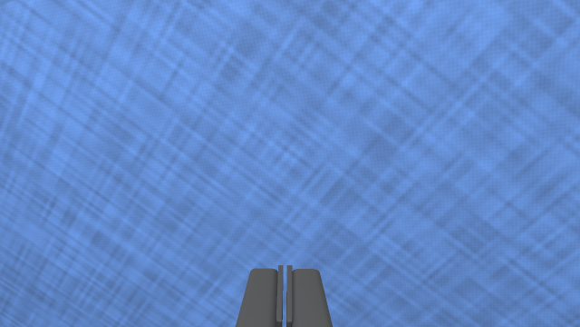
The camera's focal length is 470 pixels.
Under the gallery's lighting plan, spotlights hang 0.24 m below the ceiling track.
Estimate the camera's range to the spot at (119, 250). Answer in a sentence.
The range from the camera to the spot at (119, 250) is 0.246 m.

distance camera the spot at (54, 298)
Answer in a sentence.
The range from the camera to the spot at (54, 298) is 0.271 m.

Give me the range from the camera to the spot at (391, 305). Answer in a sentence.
The range from the camera to the spot at (391, 305) is 0.224 m.

